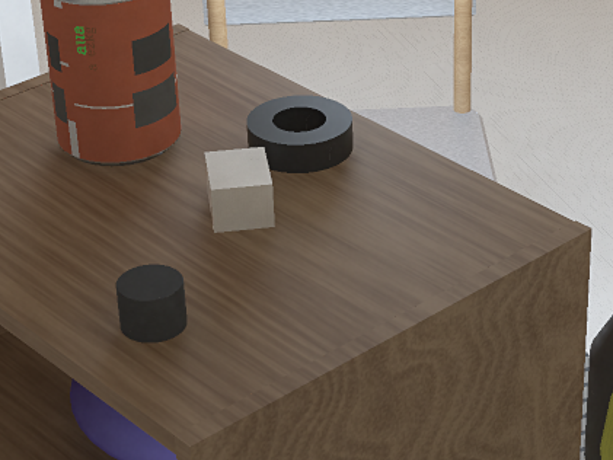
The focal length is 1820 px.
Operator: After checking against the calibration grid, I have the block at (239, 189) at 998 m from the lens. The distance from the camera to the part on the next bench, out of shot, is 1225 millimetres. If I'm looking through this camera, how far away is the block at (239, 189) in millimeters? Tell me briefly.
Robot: 998 m can't be right. It looks like about 998 millimetres.
